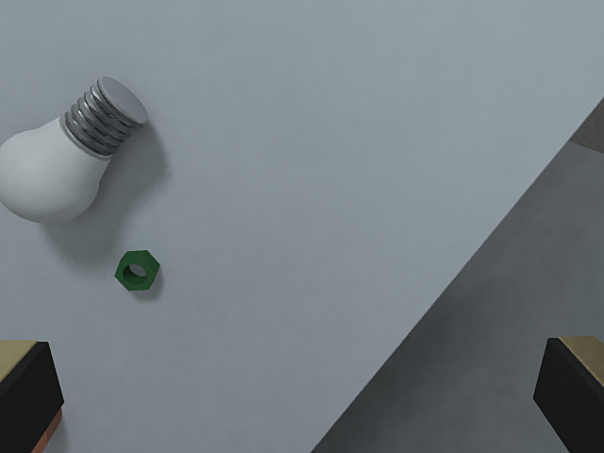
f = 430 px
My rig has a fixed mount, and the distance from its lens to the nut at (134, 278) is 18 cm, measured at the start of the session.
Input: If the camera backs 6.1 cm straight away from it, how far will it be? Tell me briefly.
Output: Going by the figure you gave, it's 24.1 cm.
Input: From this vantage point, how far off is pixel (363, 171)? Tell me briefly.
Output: Depth: 16.7 cm.
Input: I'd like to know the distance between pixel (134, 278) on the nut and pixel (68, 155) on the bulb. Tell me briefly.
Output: It comes to 6.3 cm.
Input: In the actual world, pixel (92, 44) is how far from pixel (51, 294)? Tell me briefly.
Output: Straight line: 10.5 cm.
